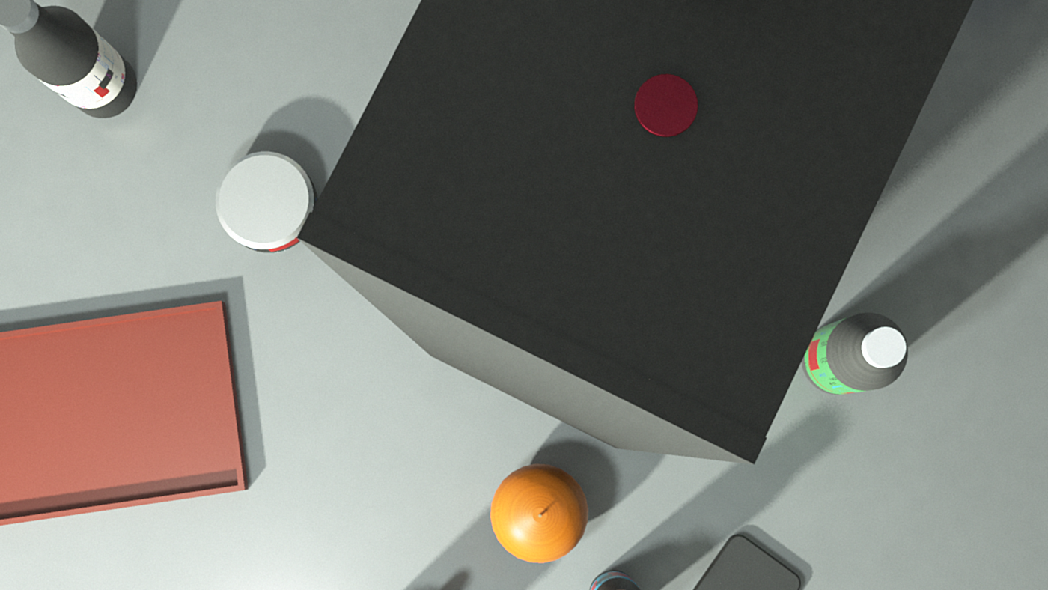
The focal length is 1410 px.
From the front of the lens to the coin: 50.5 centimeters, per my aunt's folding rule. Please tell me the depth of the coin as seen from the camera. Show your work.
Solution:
Depth ~ 50.5 cm (your figure)
No estimate is needed, so the answer is 50.5 cm.
